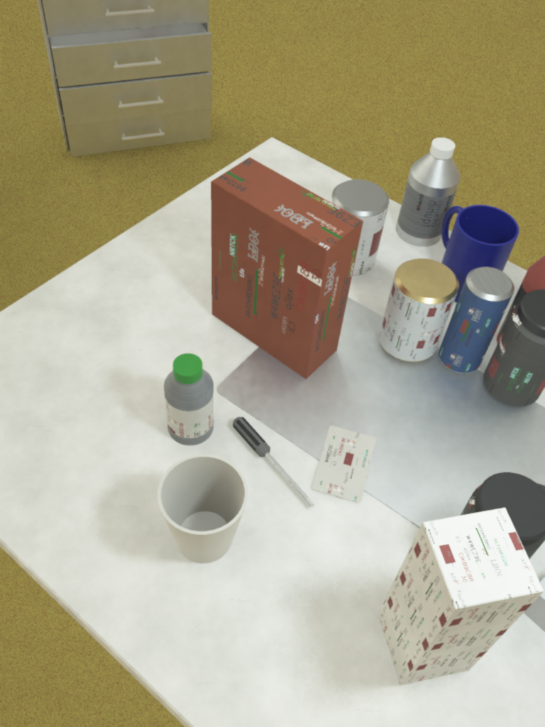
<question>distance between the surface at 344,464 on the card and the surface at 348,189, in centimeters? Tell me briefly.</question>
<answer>About 36.1 centimetres, straight-line.</answer>
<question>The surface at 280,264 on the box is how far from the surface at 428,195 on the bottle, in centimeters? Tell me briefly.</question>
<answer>About 30.8 centimetres apart.</answer>
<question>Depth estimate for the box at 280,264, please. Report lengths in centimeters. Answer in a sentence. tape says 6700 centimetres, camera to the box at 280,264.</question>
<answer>It looks closer to 74.3 centimetres, so I'd double-check that 6700 centimetres.</answer>
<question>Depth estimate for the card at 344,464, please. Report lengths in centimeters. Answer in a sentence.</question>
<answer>It's 76.8 centimetres away.</answer>
